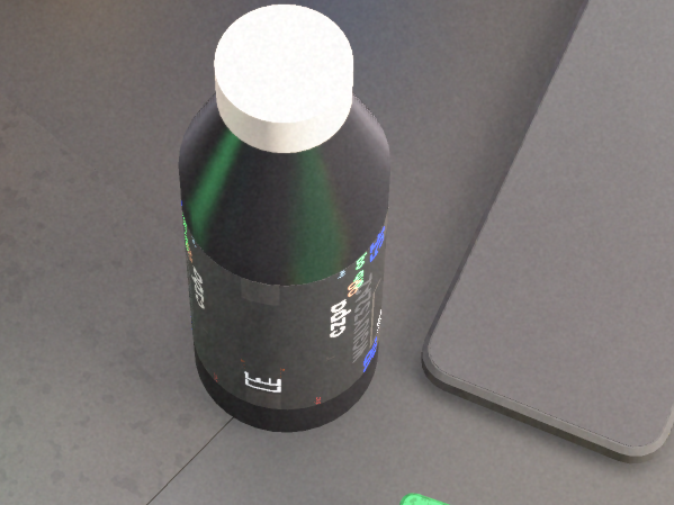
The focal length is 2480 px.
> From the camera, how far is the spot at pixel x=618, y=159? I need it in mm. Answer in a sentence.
The distance between the lens and the spot at pixel x=618, y=159 is 683 mm.
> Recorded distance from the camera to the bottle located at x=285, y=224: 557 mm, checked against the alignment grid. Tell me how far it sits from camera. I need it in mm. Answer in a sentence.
The range from the camera to the bottle located at x=285, y=224 is 557 mm.
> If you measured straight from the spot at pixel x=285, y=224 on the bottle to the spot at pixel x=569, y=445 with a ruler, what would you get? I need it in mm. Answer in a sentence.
Measured in 3D, the distance from the spot at pixel x=285, y=224 on the bottle to the spot at pixel x=569, y=445 is 133 mm.
